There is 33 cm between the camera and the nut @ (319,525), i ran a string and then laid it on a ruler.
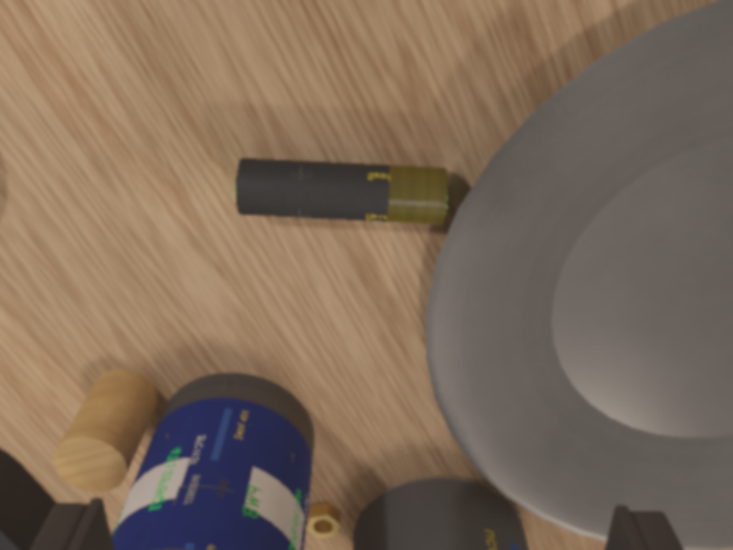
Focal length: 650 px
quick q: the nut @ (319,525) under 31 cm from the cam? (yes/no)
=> no
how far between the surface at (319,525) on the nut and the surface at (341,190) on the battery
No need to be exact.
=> 19 cm
